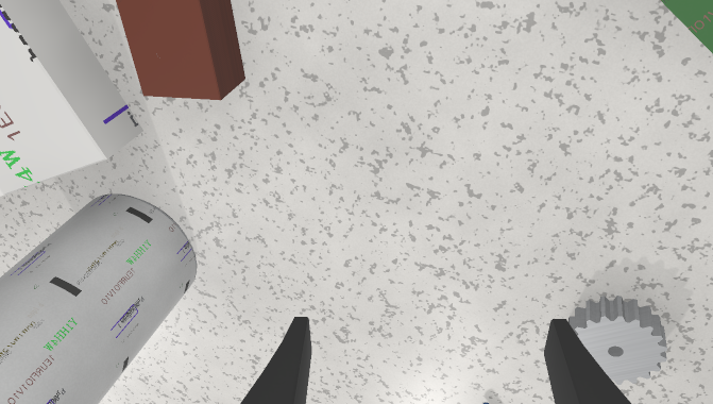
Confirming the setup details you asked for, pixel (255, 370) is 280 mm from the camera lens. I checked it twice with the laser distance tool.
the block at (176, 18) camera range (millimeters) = 174
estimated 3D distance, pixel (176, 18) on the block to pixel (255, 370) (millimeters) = 165
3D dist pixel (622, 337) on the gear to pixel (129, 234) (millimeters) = 171
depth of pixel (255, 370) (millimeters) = 280
